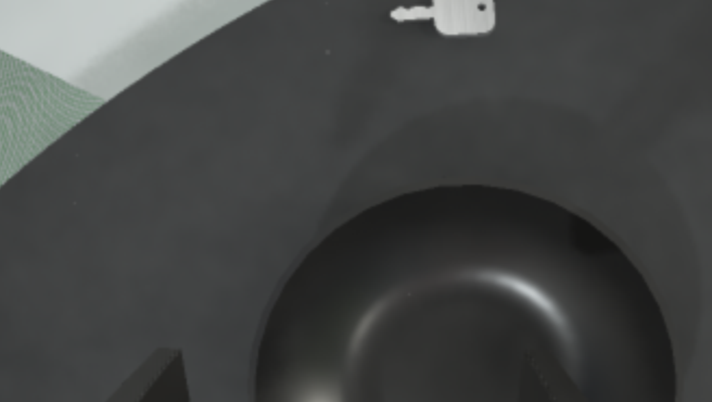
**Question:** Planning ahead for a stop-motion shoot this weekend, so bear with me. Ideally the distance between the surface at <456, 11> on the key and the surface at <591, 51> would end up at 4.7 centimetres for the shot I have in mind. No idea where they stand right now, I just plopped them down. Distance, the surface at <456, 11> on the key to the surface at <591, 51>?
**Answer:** ~6.4 centimetres

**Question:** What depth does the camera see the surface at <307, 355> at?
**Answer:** ~19.9 centimetres

